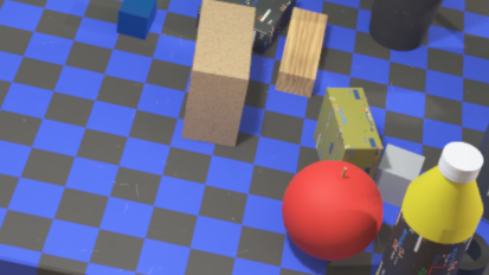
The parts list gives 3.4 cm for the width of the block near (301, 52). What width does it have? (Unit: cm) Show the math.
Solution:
Real size ≈ 3.4 cm, as given
No estimate is needed, so the answer is 3.4 cm.
